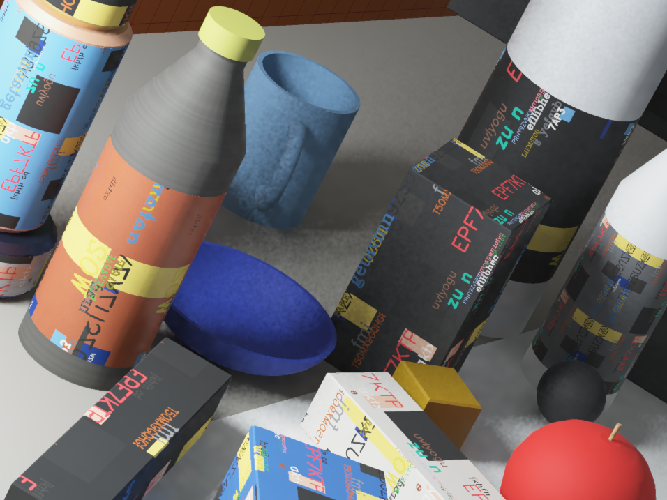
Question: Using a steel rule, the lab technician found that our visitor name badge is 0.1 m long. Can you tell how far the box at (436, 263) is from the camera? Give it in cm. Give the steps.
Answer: Physical size: about 13.2 cm
Edge pixels: (378, 371), (493, 161)
Apparent size = sqrt((493 - 378)^2 + (371 - 161)^2) = 239 px
Focal length: about 3310 px
Depth = focal length * physical size / apparent size = 3310 * 13.2 / 239 = 182.8 cm
